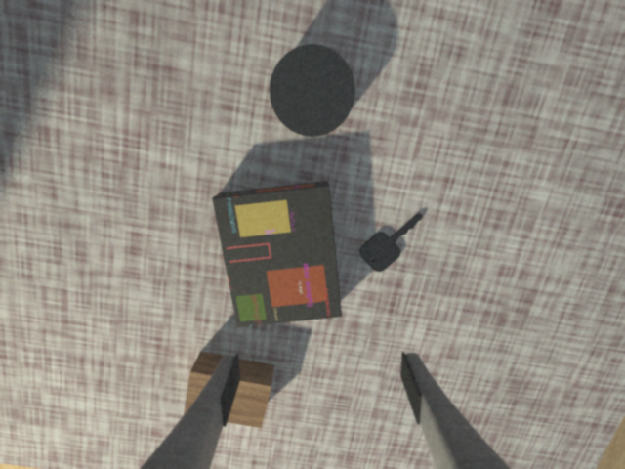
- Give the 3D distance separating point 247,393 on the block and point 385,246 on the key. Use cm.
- ~16.3 centimetres
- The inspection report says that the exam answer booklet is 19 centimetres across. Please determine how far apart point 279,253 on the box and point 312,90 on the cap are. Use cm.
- ~11.2 centimetres
